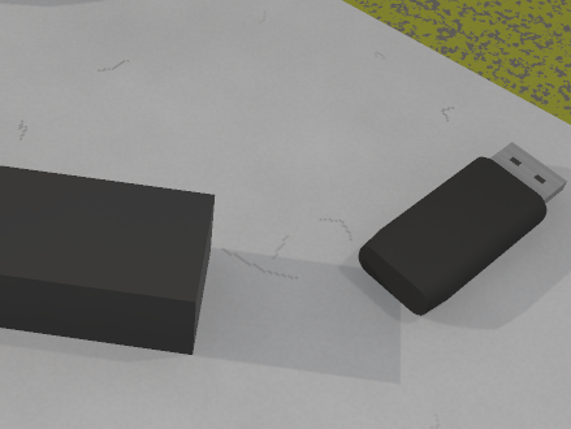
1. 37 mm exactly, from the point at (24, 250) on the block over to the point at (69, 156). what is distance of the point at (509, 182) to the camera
173 mm
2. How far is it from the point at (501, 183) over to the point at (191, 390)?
68 mm
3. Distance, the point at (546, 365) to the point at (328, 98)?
69 mm
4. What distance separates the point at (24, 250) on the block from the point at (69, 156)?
37 mm
